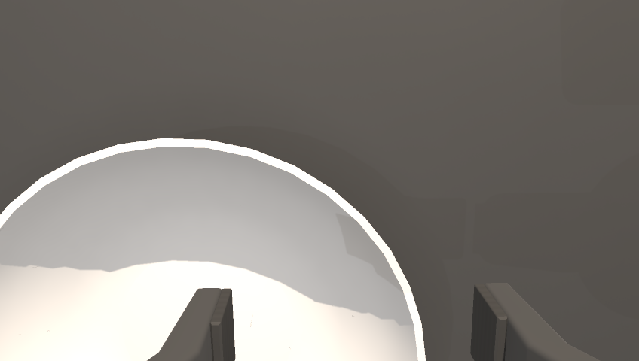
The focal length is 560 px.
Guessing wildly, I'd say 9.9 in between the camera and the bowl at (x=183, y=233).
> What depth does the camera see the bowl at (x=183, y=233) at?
about 9.6 in
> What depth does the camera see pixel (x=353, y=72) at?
about 9.2 in
